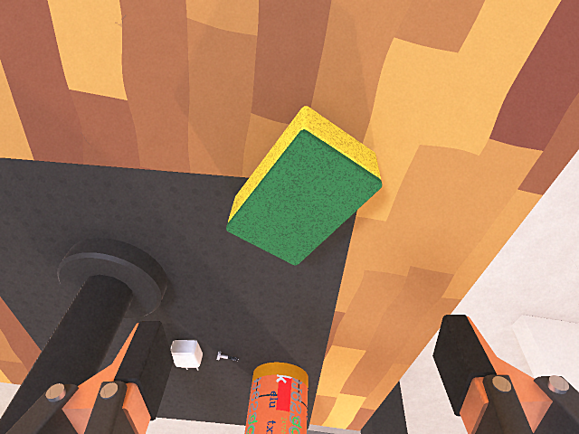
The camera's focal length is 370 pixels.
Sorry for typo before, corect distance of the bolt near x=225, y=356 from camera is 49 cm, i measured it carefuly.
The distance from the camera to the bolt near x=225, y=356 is 49 cm.
